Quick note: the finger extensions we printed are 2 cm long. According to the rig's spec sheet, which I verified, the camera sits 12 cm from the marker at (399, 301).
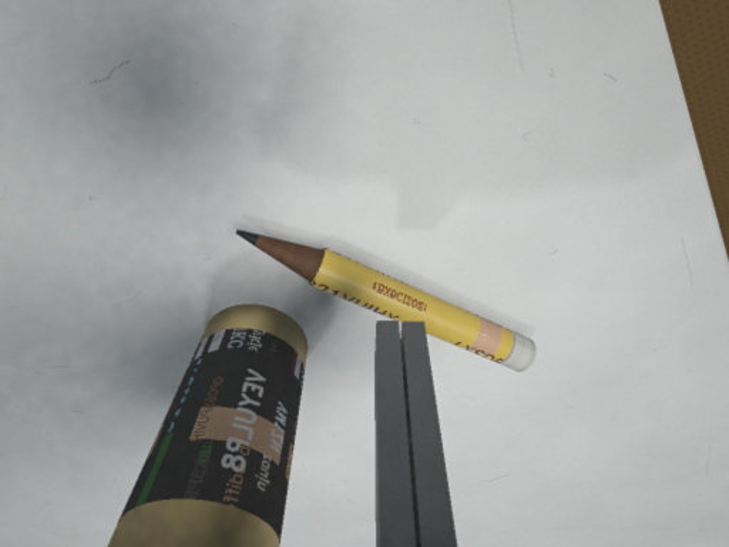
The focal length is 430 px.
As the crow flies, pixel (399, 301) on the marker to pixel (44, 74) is 10 cm.
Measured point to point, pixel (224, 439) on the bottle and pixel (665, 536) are 25 cm apart.
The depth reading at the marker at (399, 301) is 12 cm.
